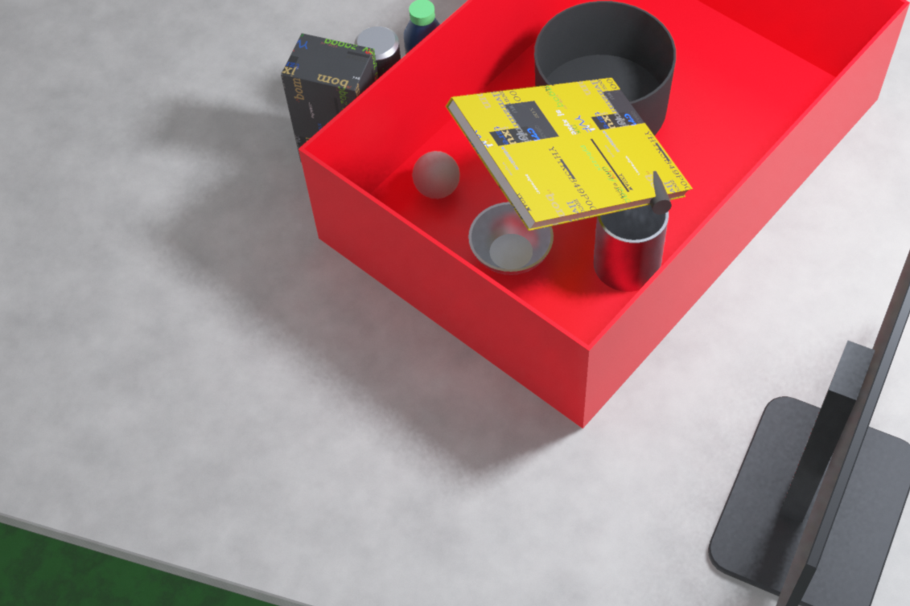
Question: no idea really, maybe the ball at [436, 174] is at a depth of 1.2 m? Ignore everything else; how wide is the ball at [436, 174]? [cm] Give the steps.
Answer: Depth ≈ 161.2 cm
Edge pixels: (413, 174), (459, 174)
Apparent span = 459 − 413 = 46 px
Focal length ≈ 1360 px
Actual span = depth × apparent span / focal length = 161.2 × 46 / 1360 = 5.5 cm
